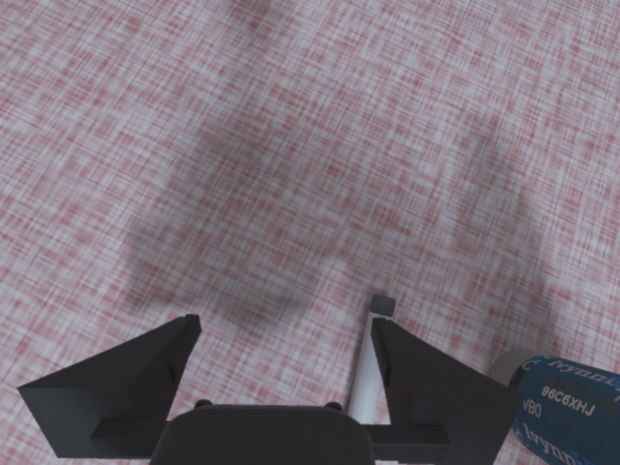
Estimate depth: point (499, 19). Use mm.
191 mm
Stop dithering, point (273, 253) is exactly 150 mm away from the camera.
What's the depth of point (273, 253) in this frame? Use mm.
150 mm
